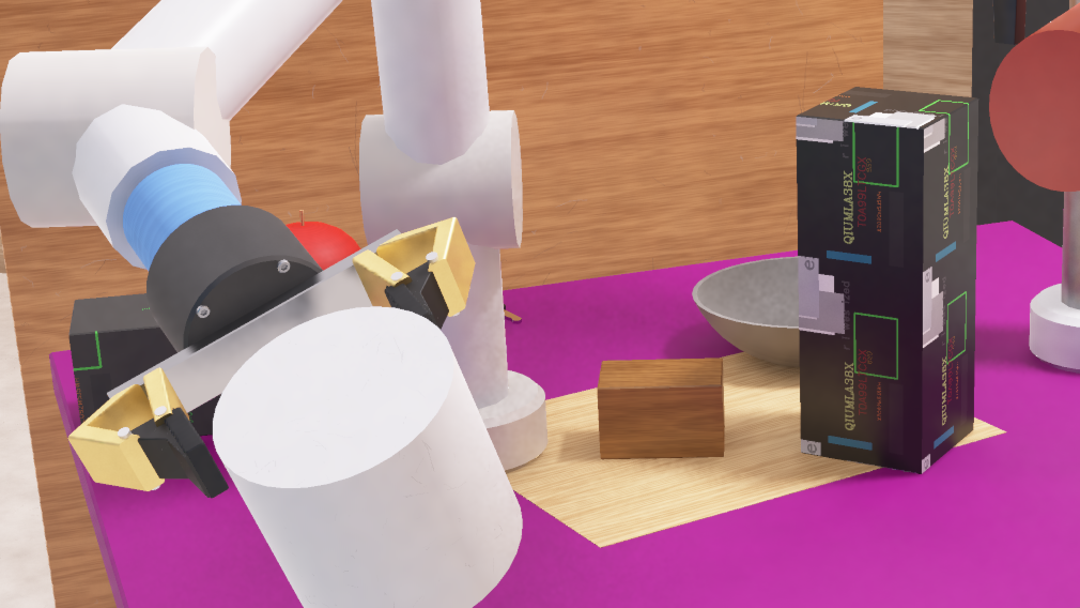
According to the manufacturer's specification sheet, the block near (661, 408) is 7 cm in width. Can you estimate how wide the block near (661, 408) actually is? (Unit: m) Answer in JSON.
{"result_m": 0.07}
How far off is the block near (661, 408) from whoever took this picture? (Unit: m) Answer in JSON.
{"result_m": 1.28}
